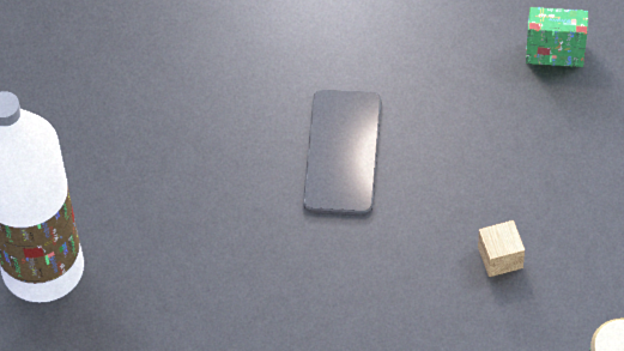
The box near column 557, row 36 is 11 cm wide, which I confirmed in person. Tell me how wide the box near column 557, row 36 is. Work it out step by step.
True size ≈ 11.0 cm (as stated)
Answer: 11.0 cm
